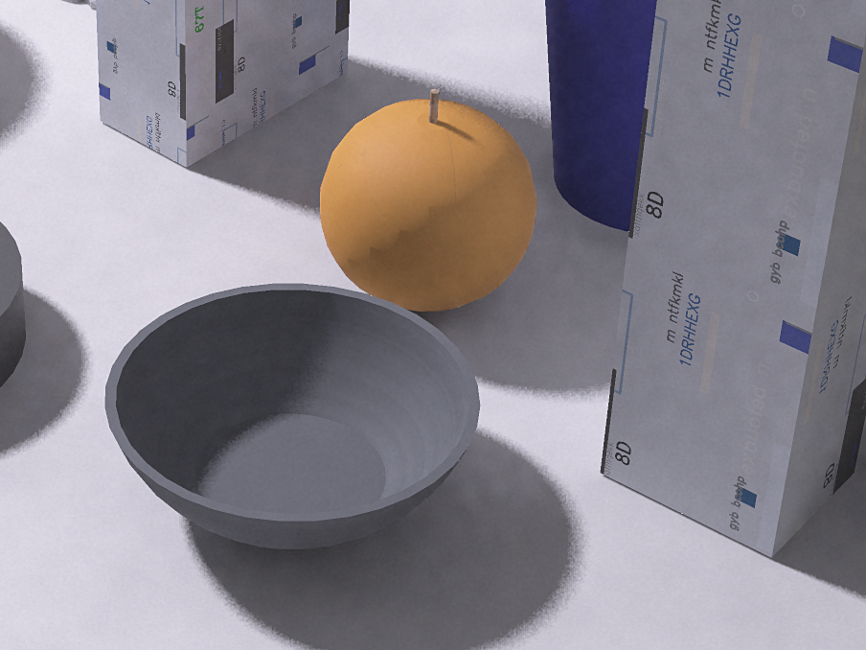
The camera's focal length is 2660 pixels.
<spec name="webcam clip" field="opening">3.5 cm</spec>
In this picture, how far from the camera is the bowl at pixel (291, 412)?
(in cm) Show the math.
Real size ≈ 9.9 cm
Opposite edges: (107, 416), (478, 416)
Apparent size = 478 - 107 = 371 px
Depth = focal length × real size / apparent size = 2660 × 9.9 / 371 = 71.0 cm
